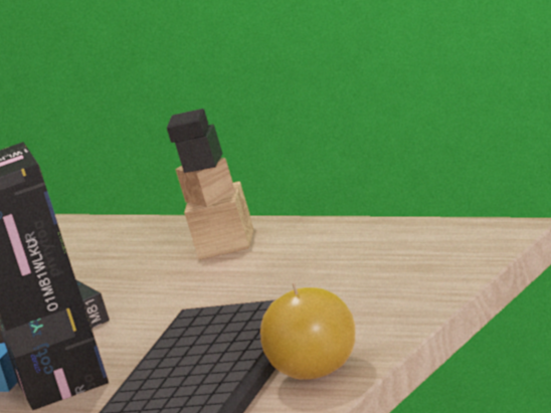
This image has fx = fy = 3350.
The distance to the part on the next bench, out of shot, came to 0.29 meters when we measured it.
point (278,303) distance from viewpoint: 2.7 meters
